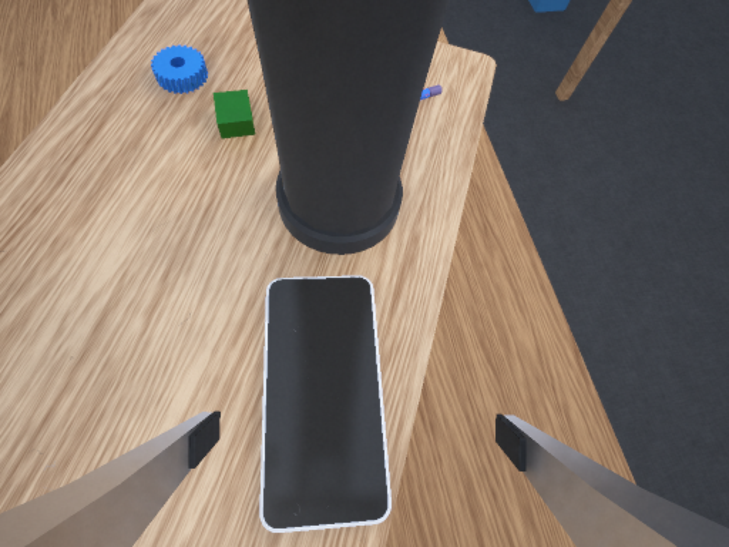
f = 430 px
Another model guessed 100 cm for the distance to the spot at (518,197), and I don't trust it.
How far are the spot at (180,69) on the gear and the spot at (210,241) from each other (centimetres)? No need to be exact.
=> ~16 cm
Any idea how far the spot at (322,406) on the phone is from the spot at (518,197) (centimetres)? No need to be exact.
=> ~127 cm
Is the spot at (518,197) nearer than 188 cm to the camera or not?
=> Yes
